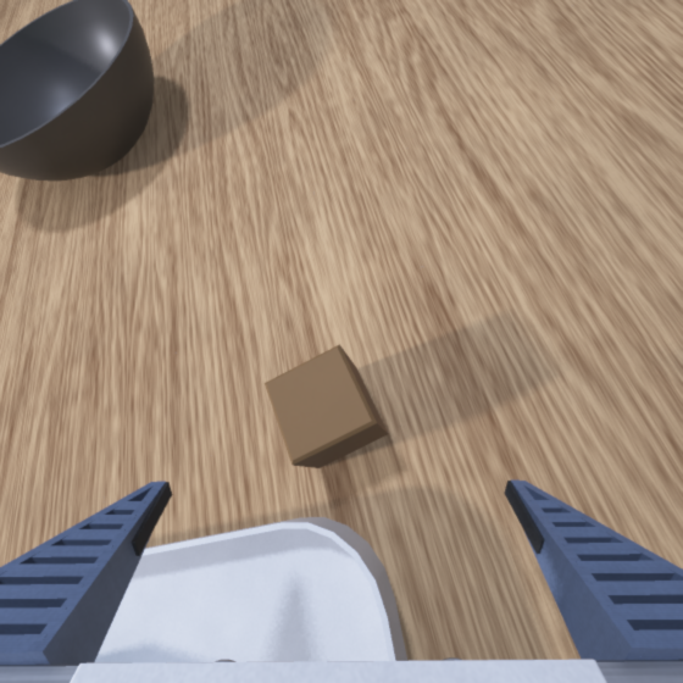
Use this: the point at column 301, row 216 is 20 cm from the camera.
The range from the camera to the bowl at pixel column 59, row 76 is 28.5 cm.
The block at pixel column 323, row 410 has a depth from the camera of 12.2 cm.
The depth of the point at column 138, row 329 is 20 cm.
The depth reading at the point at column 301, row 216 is 20 cm.
